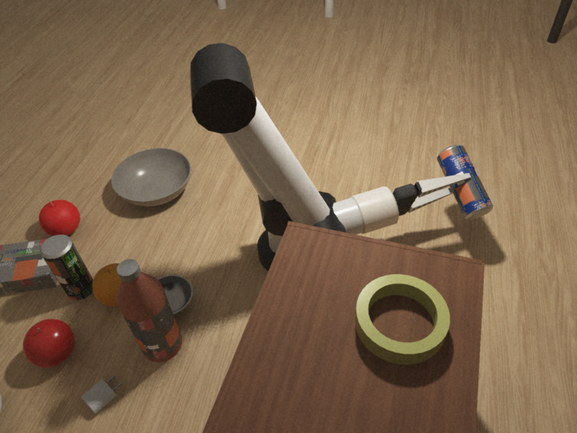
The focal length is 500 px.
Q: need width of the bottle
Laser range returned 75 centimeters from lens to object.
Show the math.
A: Depth ≈ 75.0 cm (your figure)
Opposite edges: (126, 320), (167, 299)
Size in the image = √((167 - 126)² + (320 - 299)²) = 46 px
Physical size = depth · size in the image / focal length = 75.0 · 46 / 500 = 6.9 cm
